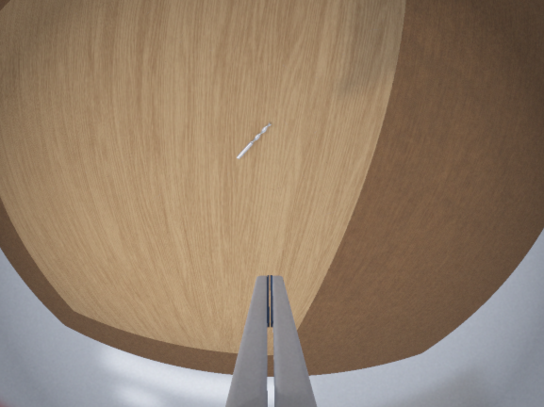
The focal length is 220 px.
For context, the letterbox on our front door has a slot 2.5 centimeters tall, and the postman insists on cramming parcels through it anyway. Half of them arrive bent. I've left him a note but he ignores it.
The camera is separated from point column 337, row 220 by 36.7 centimeters.
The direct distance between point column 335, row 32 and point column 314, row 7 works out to 4.4 centimeters.
